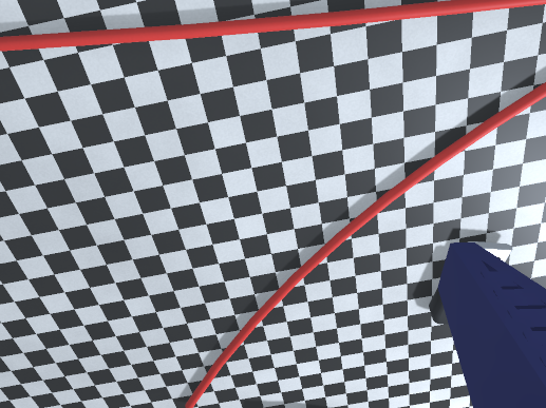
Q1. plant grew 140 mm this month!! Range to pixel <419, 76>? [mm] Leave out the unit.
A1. 191

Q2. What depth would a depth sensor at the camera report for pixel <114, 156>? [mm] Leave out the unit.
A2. 198

